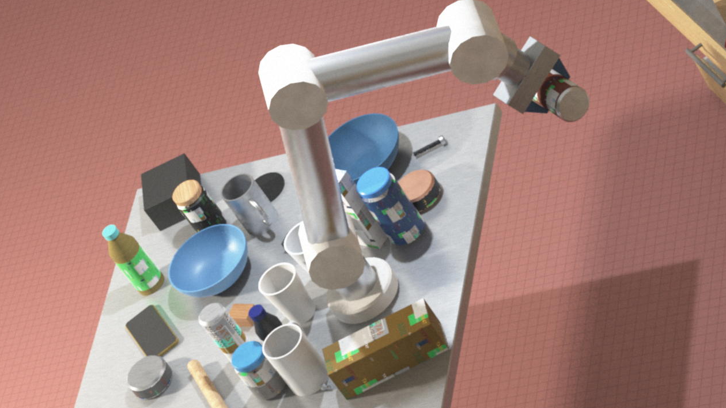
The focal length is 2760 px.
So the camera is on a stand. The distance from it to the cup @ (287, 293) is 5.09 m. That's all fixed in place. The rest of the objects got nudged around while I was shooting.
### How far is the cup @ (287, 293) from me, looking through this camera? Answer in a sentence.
The camera is 5.09 m from the cup @ (287, 293).

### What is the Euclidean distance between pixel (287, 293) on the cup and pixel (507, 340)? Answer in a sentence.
It comes to 0.85 m.

